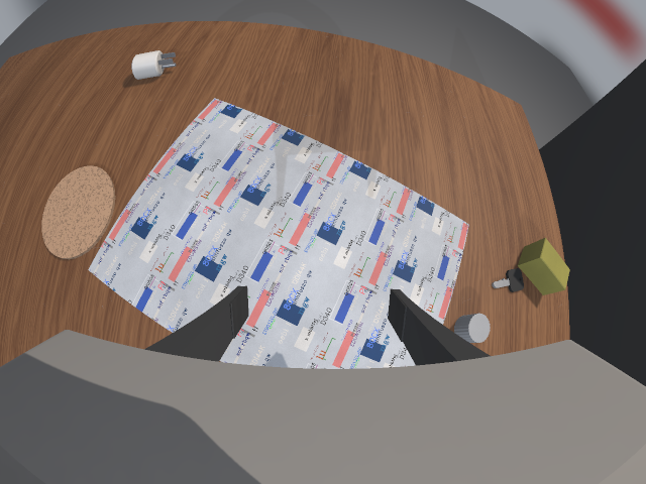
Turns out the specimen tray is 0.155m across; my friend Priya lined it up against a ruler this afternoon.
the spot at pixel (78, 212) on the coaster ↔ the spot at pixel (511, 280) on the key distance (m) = 0.434
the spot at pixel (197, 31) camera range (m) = 0.29
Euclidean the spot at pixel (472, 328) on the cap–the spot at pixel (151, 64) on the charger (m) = 0.419
